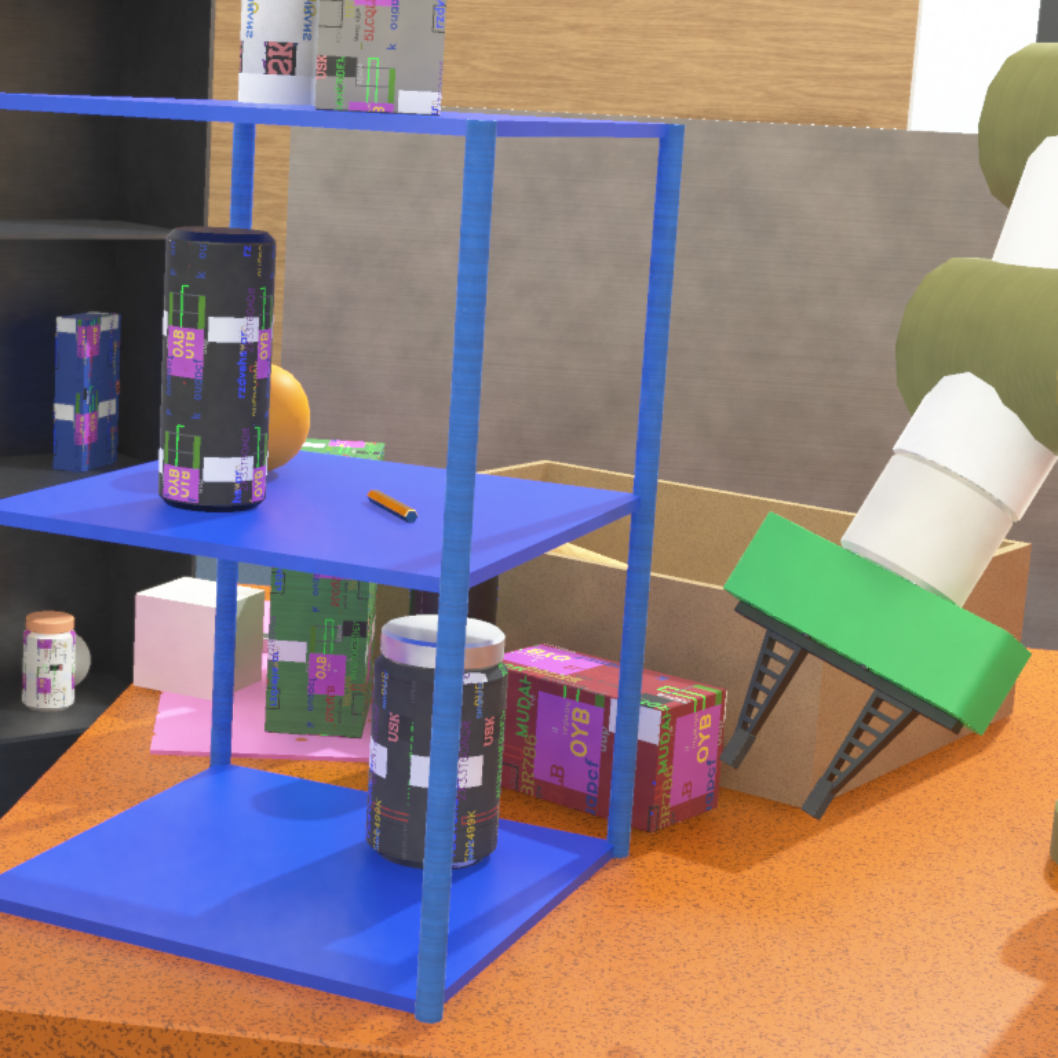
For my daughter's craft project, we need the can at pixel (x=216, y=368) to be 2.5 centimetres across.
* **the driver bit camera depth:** 107.2 centimetres
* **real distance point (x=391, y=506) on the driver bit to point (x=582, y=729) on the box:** 24.7 centimetres
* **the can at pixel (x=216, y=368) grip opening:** 5.1 centimetres
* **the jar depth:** 112.5 centimetres
